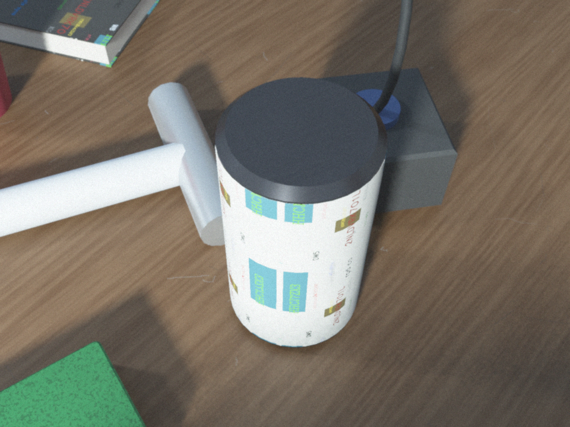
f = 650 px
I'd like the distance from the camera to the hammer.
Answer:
~36.2 cm.
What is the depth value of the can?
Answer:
~23.1 cm.
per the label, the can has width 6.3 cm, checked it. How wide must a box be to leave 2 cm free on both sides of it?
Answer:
10.3 cm.
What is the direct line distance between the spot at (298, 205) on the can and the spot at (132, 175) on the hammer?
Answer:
~16 cm.
